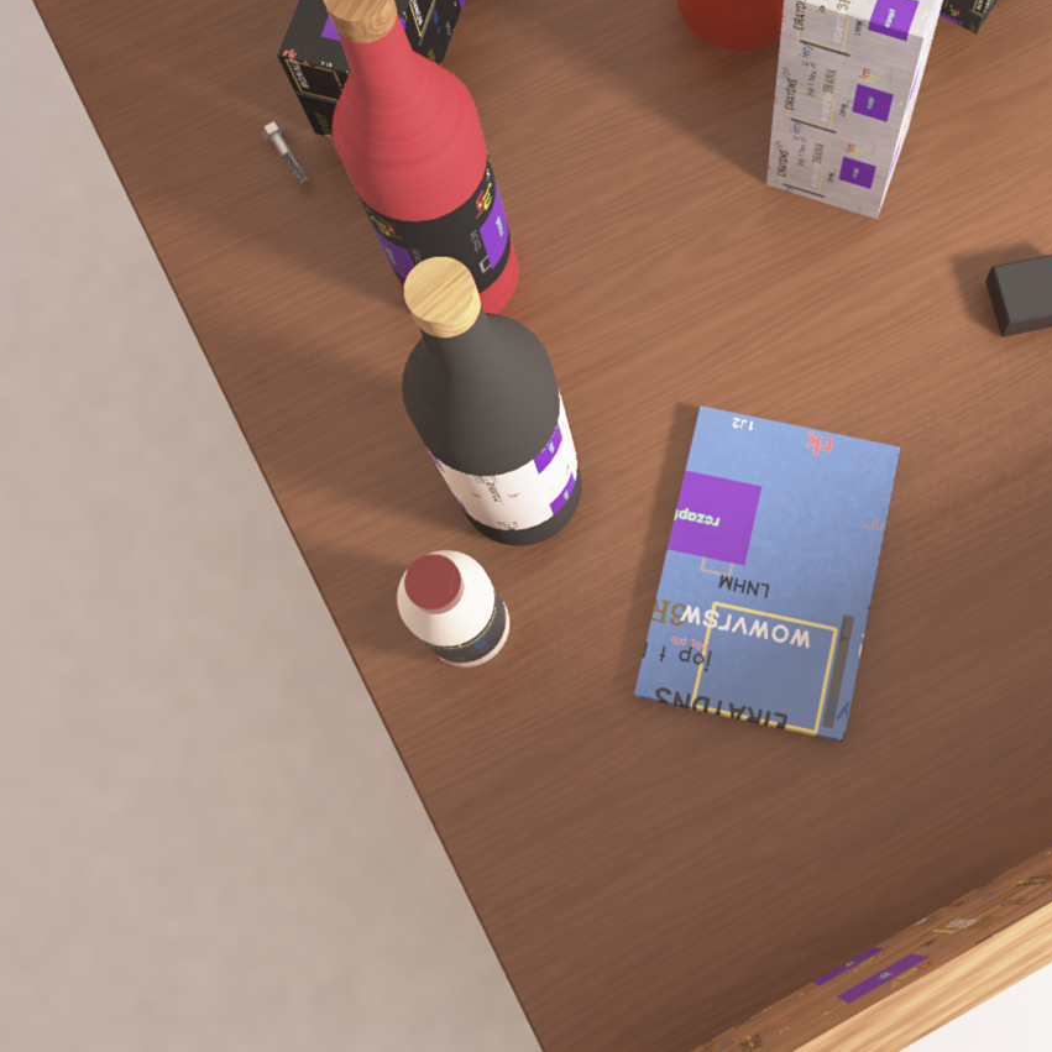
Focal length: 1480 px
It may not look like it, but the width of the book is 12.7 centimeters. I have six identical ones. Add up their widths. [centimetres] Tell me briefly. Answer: It works out to 76.2 centimeters.
